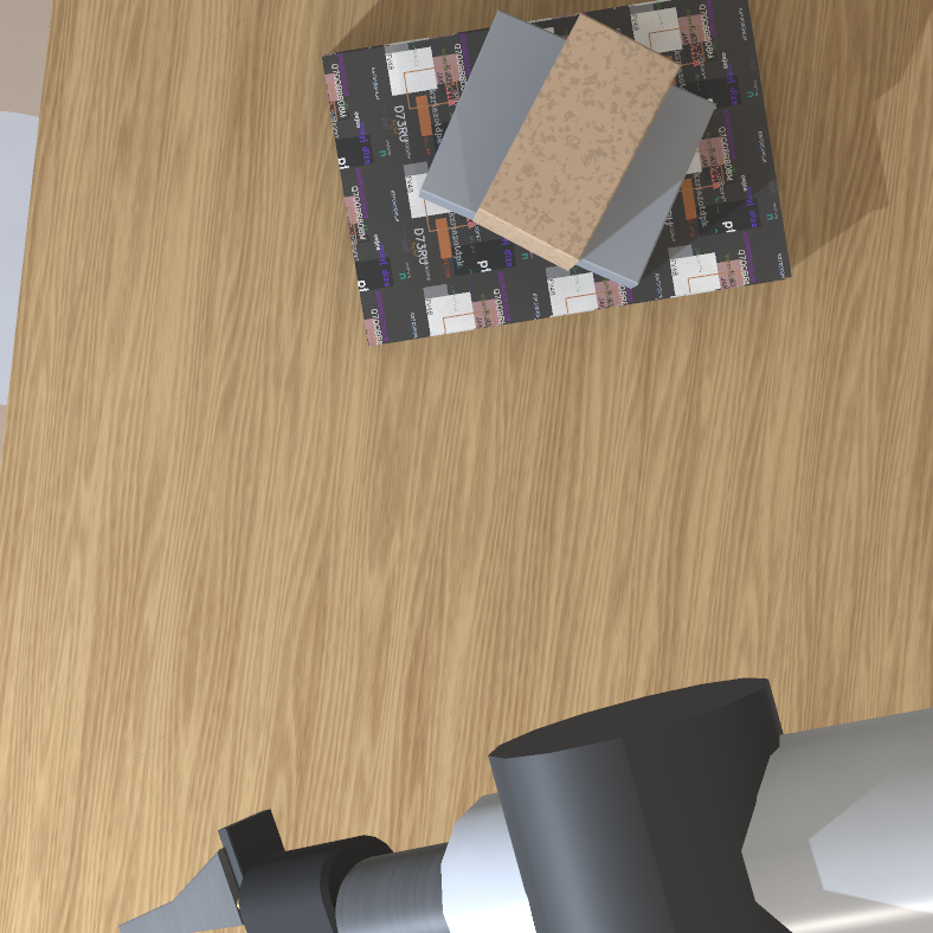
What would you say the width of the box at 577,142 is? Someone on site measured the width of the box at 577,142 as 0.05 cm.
Roughly 0.05 m. The 0.05 cm figure must have the wrong number or unit.

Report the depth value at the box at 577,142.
1.23 m

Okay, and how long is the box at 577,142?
0.1 m

